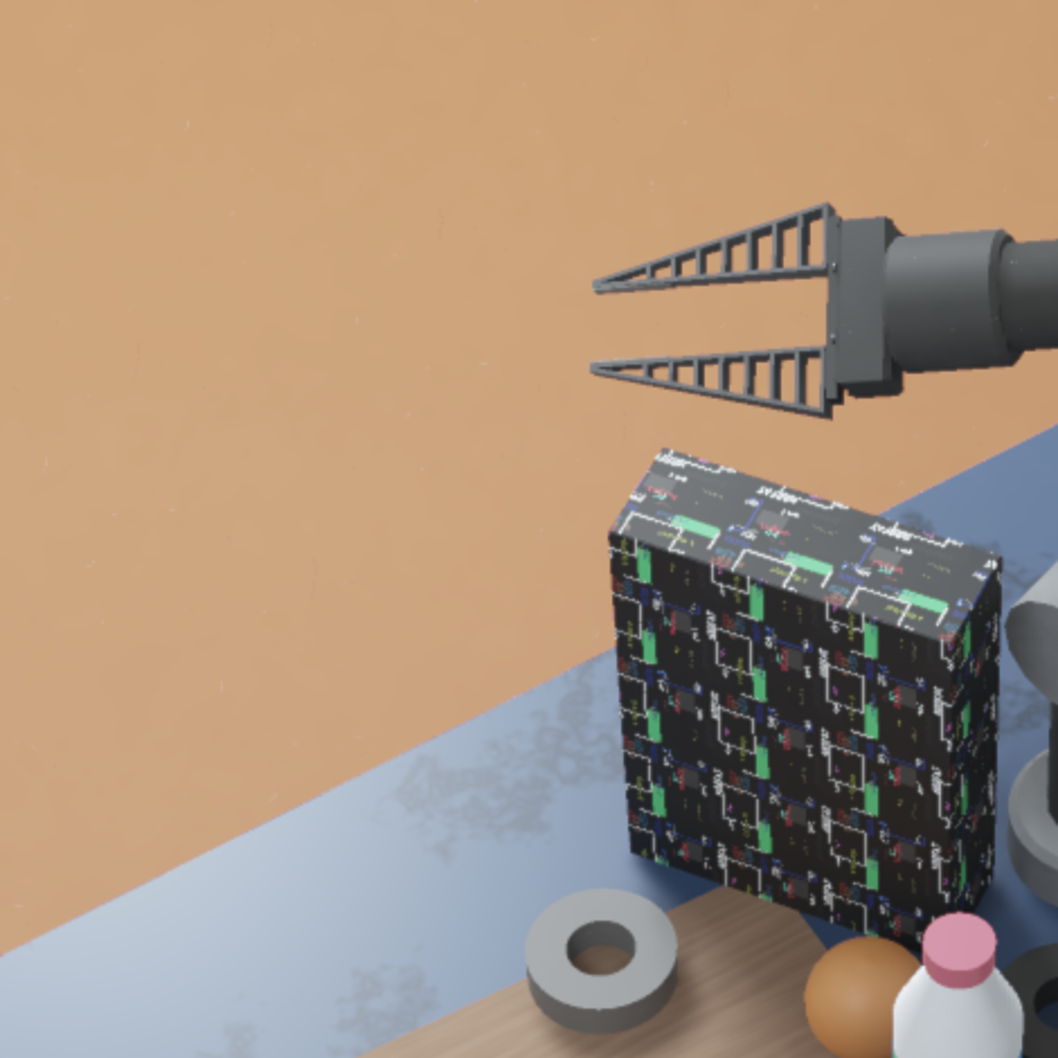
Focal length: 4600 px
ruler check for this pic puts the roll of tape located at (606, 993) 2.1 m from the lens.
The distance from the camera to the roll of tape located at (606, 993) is 2.1 m.
